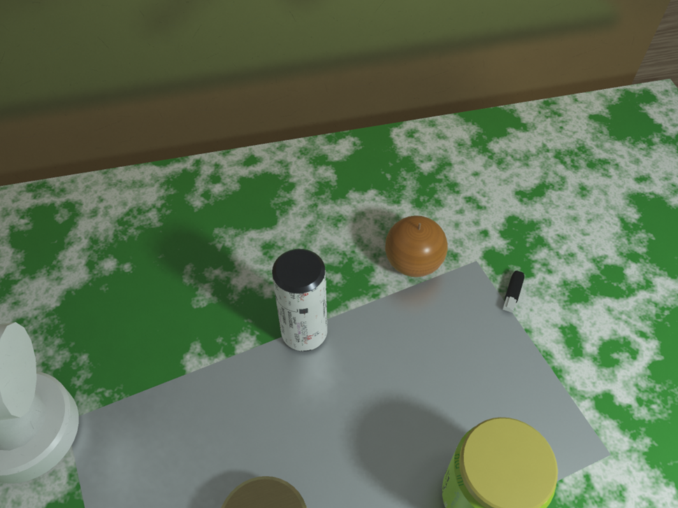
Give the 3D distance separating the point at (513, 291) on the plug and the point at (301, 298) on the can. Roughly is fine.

11in

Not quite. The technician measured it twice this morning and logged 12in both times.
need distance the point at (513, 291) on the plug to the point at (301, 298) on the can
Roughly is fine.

12in

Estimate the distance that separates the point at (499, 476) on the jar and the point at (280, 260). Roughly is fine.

12in

